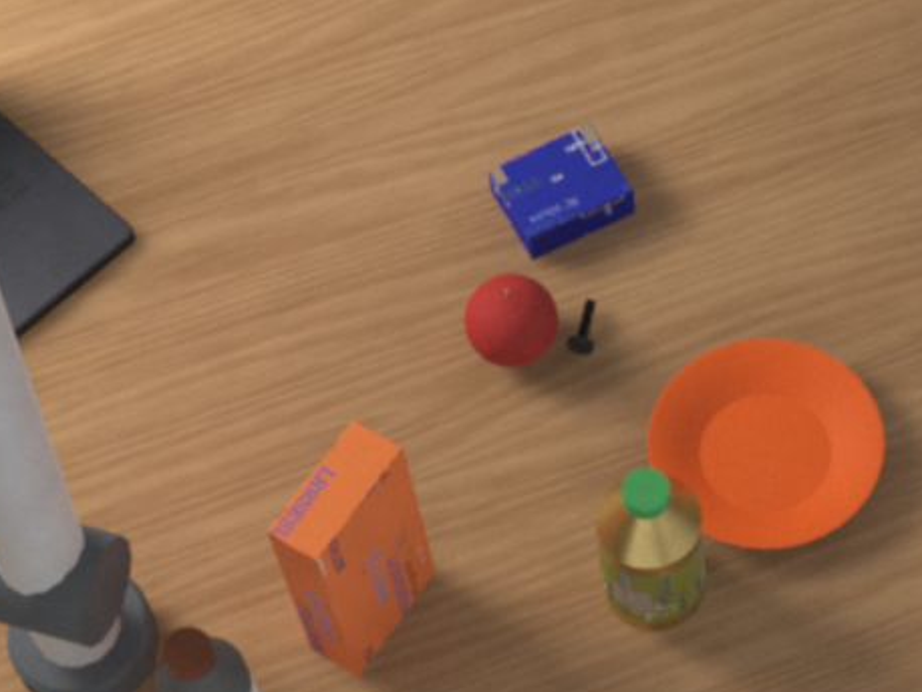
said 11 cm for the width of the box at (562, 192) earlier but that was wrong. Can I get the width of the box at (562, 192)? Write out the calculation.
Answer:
Distance from the camera ≈ 188.9 cm
Endpoints: (505, 217), (617, 165)
Span in the image = √((617 - 505)² + (217 - 165)²) = 123 px
Focal length ≈ 2640 px
Actual span = distance from the camera × span in the image / focal length = 188.9 × 123 / 2640 = 8.8 cm
